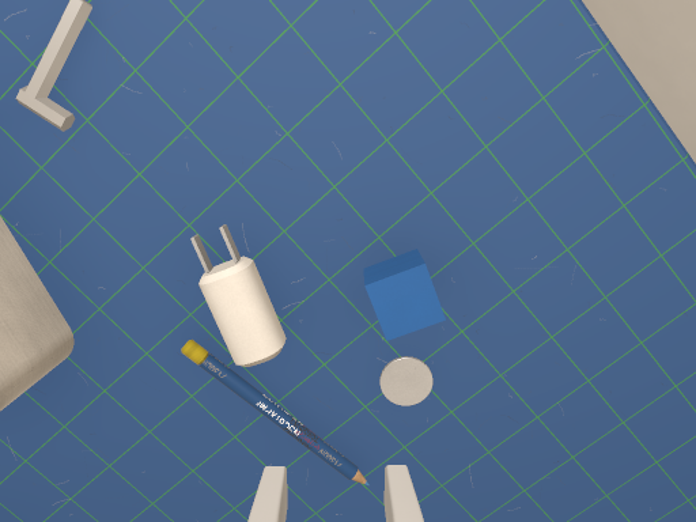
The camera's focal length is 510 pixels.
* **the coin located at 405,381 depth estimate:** 23 centimeters.
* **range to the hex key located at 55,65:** 20 centimeters.
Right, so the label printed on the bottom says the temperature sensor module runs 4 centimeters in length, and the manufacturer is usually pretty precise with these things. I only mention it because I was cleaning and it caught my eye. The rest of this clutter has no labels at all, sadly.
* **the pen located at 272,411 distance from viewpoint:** 23 centimeters.
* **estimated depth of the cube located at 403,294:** 20 centimeters.
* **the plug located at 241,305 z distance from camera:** 20 centimeters.
